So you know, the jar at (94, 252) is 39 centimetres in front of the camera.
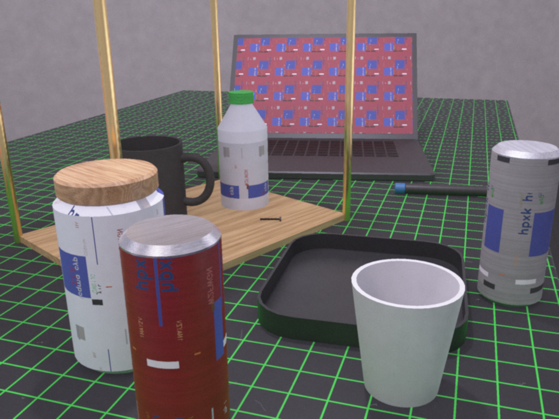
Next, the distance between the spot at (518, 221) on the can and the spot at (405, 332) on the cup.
18.5 centimetres
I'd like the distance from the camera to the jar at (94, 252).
39 centimetres
